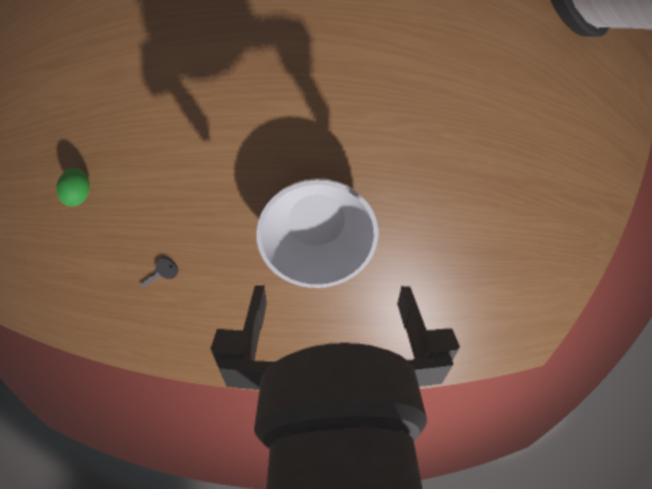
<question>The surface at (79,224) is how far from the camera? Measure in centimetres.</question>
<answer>about 21.1 centimetres</answer>
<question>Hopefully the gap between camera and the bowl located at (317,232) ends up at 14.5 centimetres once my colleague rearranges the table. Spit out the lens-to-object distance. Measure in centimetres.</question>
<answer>about 22.8 centimetres</answer>
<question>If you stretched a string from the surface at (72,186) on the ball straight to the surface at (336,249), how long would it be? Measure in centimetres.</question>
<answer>about 23.2 centimetres</answer>
